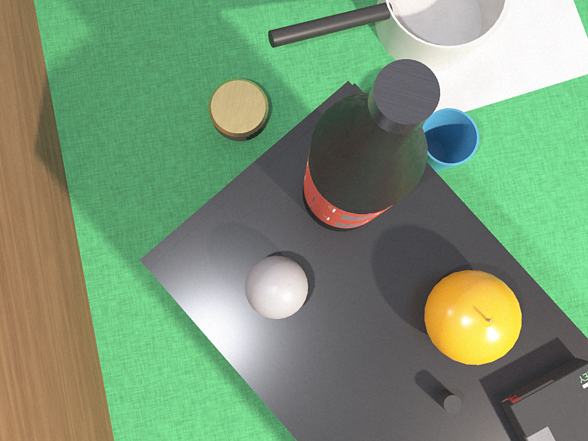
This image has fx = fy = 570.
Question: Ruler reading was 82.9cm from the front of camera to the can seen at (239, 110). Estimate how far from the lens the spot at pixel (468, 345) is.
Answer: 48.4cm

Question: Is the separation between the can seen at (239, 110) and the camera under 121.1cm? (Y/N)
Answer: Y

